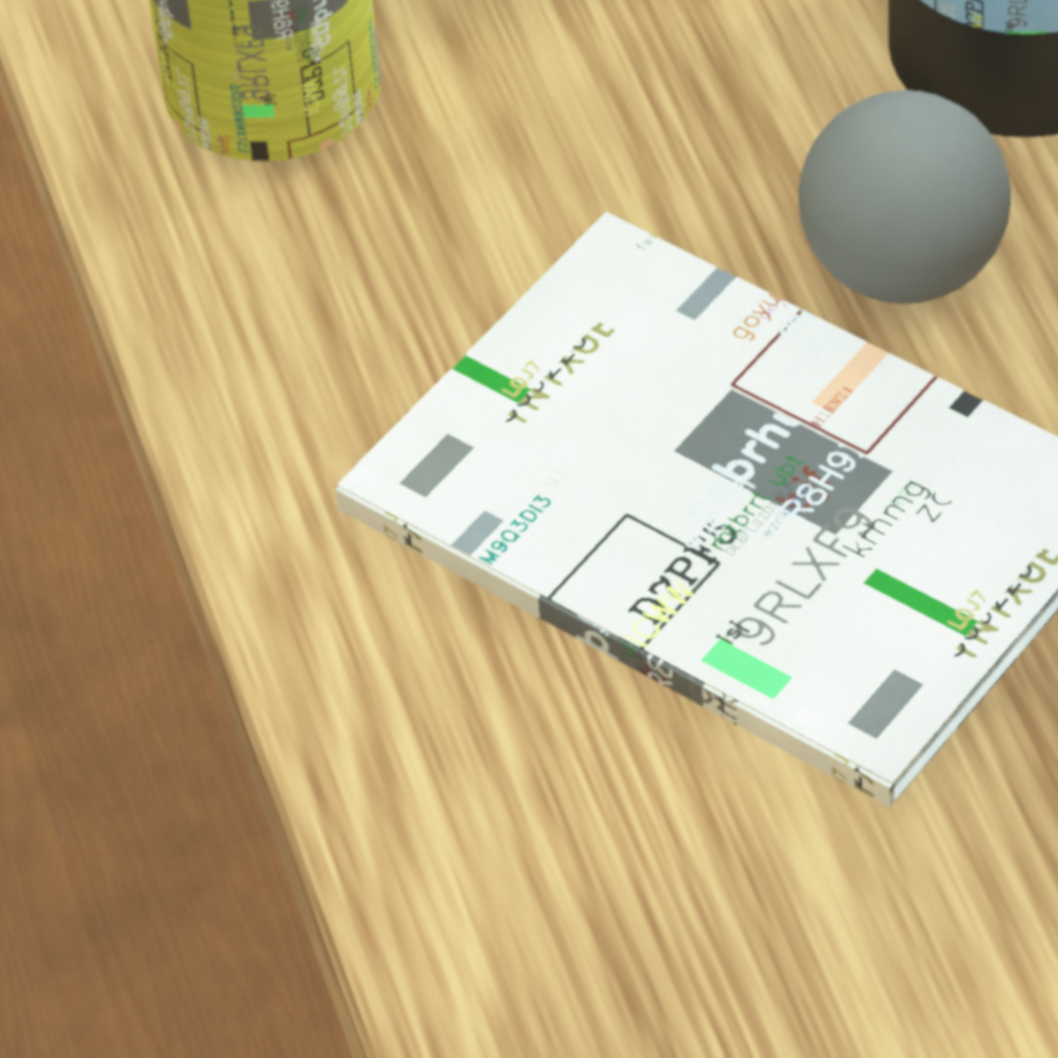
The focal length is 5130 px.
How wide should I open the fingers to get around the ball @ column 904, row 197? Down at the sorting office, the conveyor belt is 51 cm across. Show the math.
Depth ≈ 135.3 cm
Endpoints: (810, 245), (999, 150)
Span in pixels = sqrt((999 - 810)^2 + (245 - 150)^2) = 212 px
Actual span = depth * span in pixels / focal length = 135.3 * 212 / 5130 = 5.6 cm
